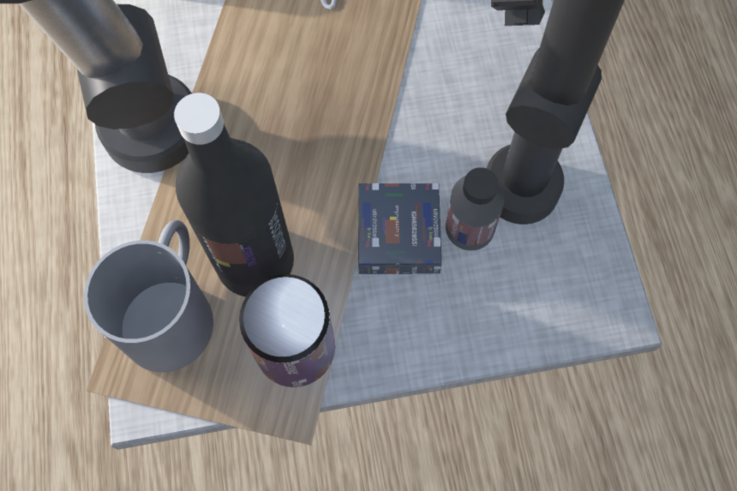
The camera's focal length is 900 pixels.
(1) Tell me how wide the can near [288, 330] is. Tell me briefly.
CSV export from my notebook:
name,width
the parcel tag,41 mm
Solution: About 70 mm.
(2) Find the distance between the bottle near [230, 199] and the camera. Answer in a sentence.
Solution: I'd say 668 mm.
